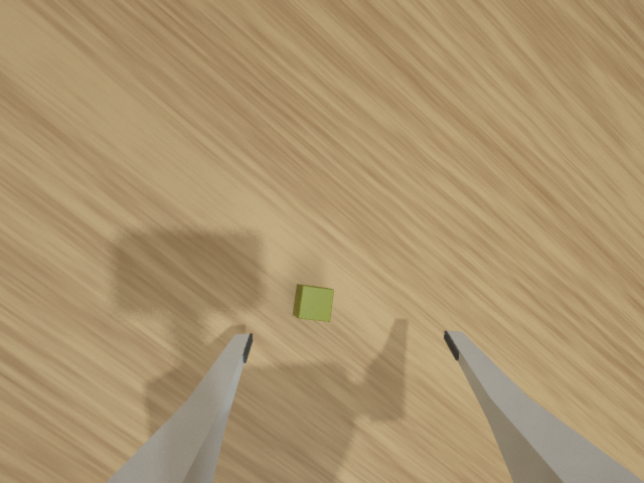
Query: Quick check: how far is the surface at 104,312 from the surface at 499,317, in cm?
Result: 23cm.
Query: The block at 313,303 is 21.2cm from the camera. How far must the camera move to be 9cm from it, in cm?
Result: 12.2cm.
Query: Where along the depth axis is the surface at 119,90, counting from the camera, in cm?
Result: 21cm.
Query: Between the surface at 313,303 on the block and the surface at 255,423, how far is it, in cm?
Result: 7.3cm.
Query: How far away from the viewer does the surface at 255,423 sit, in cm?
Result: 21.8cm.
